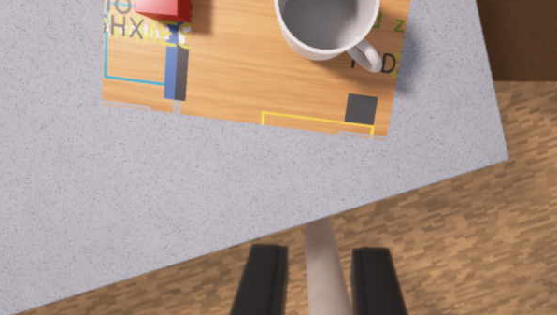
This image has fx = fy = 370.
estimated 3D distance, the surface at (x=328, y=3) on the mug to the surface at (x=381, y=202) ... 44.9 inches
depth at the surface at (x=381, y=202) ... 56.2 inches
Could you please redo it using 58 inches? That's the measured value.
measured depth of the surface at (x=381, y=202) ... 58 inches
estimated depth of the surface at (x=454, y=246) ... 59 inches
